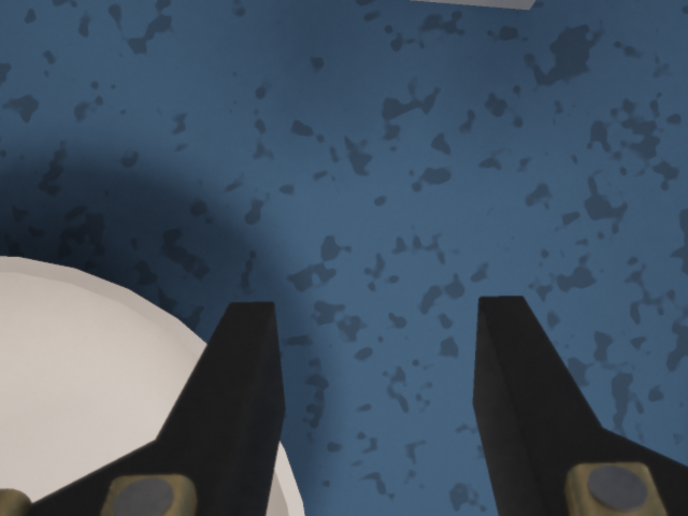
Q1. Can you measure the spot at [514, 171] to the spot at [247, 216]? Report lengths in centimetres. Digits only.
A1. 6.5

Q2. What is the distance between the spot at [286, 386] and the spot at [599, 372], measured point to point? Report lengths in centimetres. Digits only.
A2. 7.6

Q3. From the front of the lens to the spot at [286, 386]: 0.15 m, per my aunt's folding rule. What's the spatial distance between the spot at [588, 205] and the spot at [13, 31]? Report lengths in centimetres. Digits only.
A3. 13.9

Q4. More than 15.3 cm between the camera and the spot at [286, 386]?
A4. No

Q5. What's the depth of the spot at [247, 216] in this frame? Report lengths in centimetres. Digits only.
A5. 14.9

